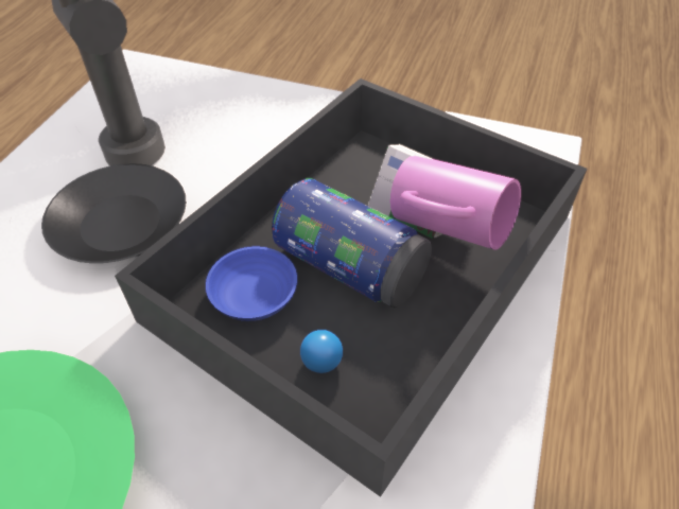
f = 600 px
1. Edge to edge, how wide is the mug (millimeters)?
66
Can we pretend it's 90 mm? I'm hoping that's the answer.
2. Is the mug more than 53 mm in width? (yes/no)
Yes
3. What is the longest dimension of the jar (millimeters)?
165
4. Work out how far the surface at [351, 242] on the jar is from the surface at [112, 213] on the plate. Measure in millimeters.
312
